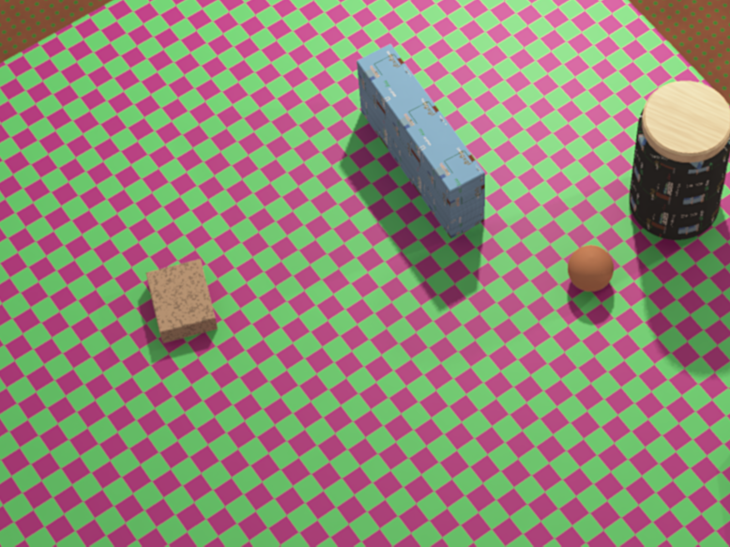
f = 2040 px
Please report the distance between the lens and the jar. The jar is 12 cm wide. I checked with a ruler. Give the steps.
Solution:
Real size = 12.0 cm (from the question)
Opposite edges: (634, 152), (726, 169)
Size in the image = sqrt((726 - 634)^2 + (169 - 152)^2) = 94 px
Depth = focal length * real size / size in the image = 2040 * 12.0 / 94 = 260.4 cm
